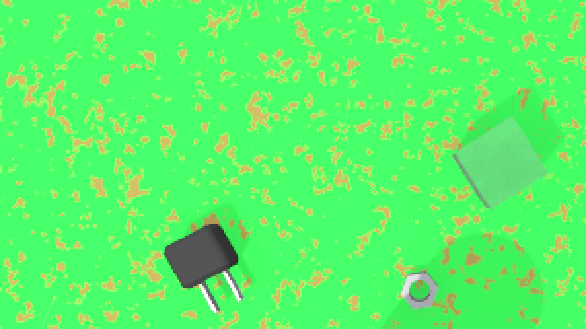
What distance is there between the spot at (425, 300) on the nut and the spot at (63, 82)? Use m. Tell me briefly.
Straight line: 0.2 m.
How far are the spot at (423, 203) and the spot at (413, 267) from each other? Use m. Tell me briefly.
Close to 0.03 m.
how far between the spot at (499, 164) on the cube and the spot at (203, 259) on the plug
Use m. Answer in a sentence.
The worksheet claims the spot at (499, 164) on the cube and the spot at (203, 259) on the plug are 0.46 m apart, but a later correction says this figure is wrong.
I'd say 0.14 m.
